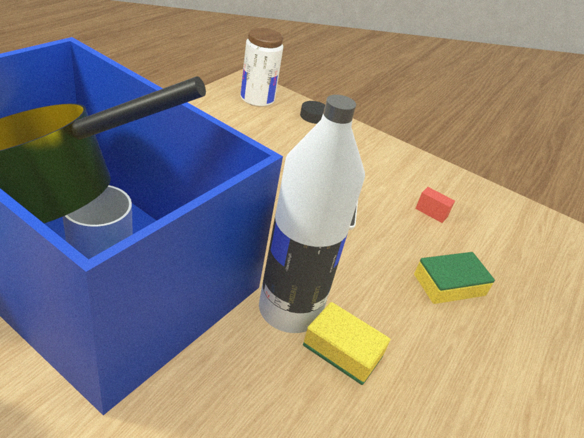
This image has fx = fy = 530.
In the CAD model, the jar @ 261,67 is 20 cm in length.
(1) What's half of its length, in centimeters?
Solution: 10 cm
